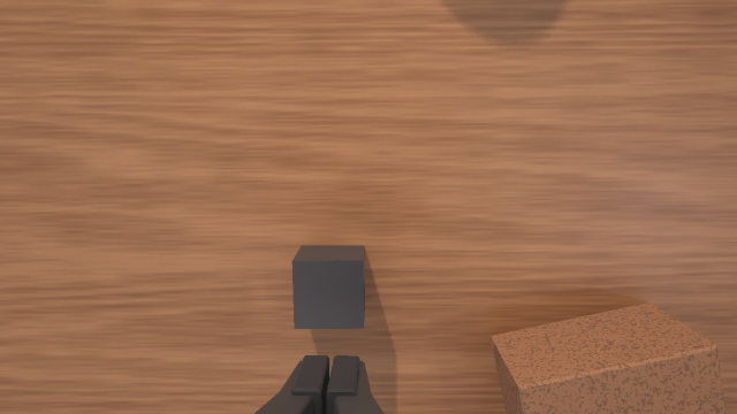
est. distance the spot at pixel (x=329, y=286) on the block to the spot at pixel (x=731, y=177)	14.5 cm
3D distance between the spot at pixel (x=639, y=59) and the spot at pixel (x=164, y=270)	18.3 cm
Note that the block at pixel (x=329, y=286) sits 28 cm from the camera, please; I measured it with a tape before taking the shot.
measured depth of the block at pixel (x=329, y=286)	28 cm
